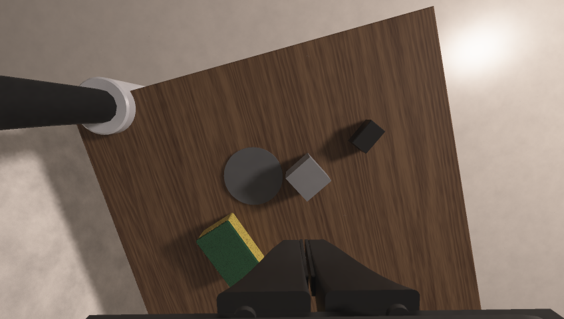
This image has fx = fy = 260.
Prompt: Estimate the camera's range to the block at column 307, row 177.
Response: 0.391 m

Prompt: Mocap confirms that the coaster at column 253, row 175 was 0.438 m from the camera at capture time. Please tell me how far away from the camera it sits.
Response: 0.438 m

